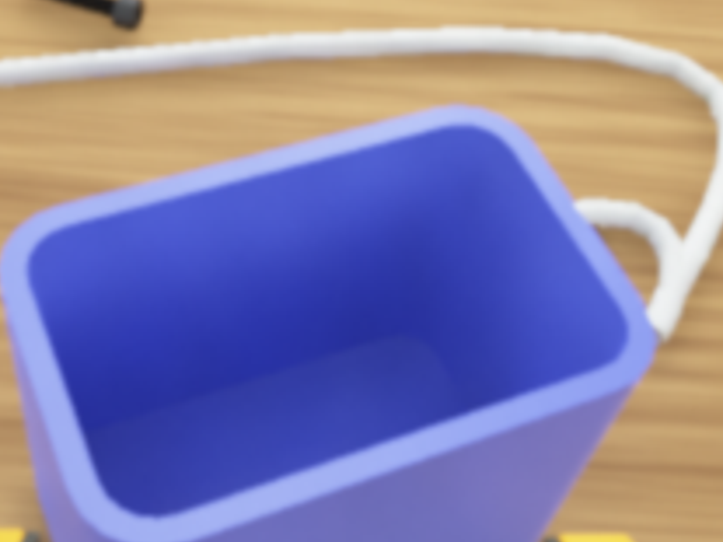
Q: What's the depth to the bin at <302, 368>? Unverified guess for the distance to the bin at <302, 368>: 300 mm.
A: ~251 mm
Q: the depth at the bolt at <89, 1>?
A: ~303 mm
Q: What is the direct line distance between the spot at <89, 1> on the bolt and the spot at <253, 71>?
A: ~46 mm
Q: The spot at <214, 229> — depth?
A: ~200 mm
